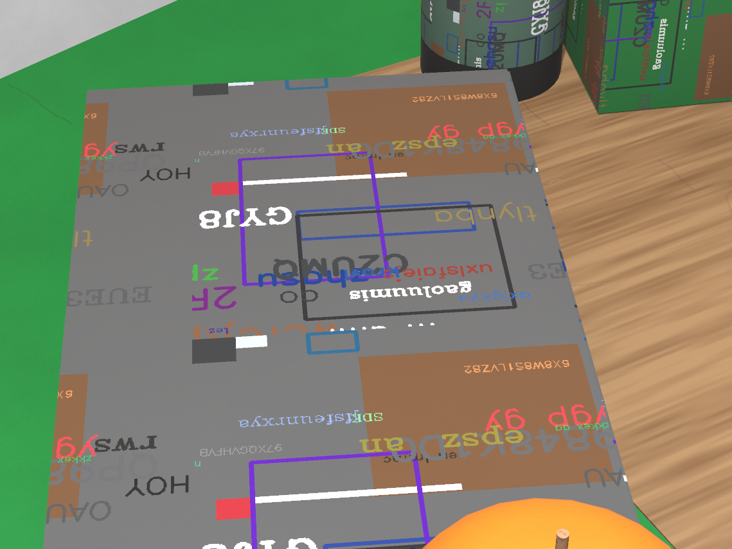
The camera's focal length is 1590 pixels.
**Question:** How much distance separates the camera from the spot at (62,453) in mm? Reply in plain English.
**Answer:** That's 412 mm.

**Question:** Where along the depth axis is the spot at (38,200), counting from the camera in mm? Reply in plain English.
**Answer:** I'd estimate 534 mm.

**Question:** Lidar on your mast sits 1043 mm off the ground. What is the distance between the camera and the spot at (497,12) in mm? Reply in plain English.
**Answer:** 552 mm from the camera.

